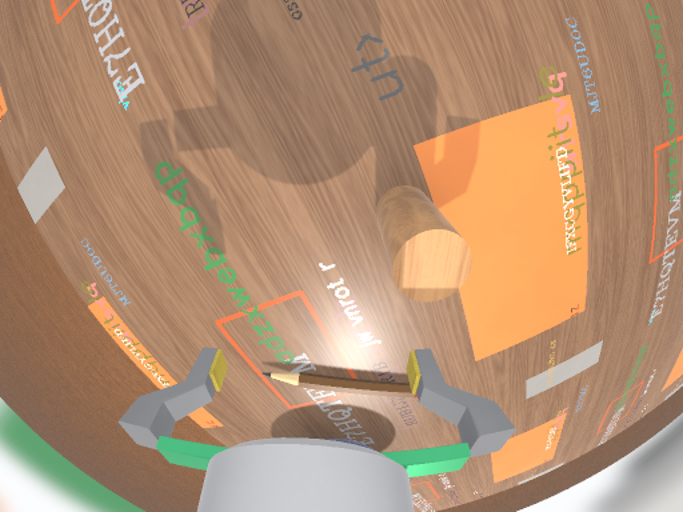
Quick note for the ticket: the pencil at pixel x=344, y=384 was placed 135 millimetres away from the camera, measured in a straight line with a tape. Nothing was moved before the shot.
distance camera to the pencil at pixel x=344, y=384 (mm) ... 135
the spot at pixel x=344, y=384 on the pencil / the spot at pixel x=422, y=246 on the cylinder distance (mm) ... 93
